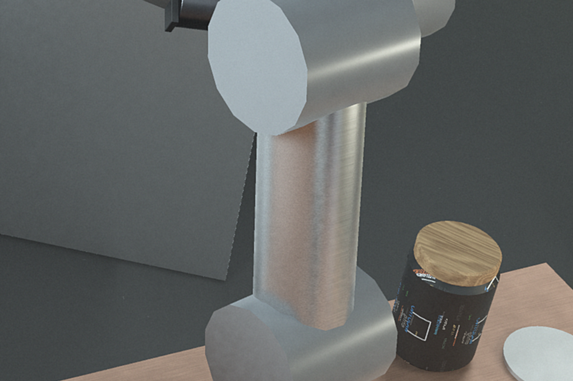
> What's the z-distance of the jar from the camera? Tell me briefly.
Roughly 1.33 meters.
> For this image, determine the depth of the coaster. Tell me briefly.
Around 1.43 meters.
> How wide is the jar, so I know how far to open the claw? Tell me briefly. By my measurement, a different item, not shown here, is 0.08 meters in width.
About 0.08 meters.
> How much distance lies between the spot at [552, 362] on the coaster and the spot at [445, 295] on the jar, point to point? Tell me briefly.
About 0.15 meters.
